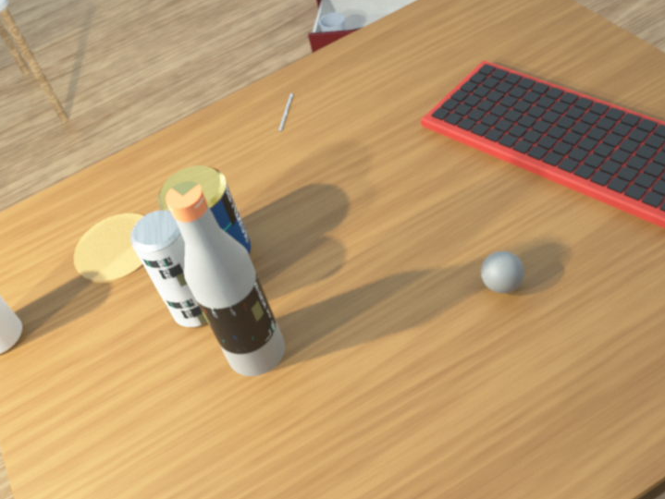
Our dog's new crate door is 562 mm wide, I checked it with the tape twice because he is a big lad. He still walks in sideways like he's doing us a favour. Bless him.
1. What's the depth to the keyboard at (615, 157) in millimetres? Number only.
873
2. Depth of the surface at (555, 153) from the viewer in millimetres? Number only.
893
